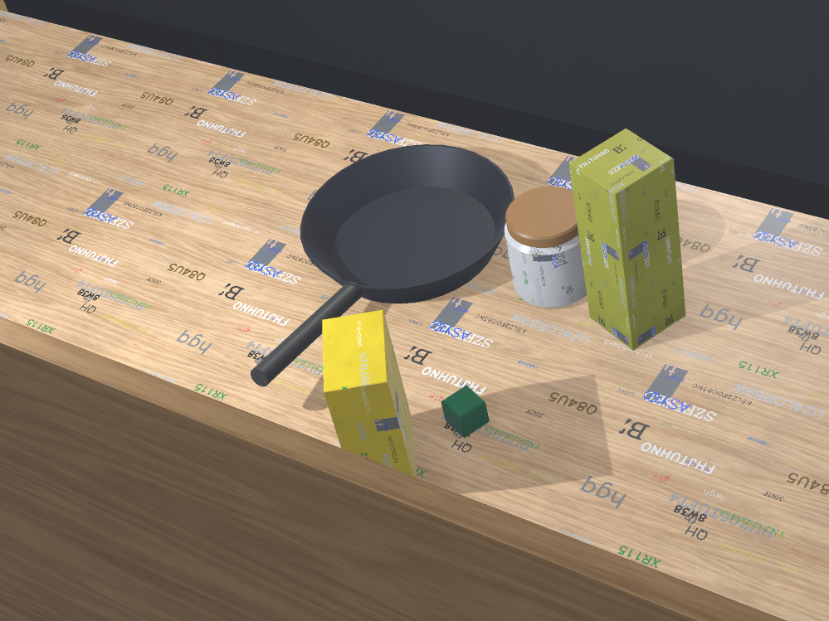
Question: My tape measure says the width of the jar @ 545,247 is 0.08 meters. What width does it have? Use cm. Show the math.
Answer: Physical size ≈ 8.0 cm (as stated)
So the width is 8.0 cm.
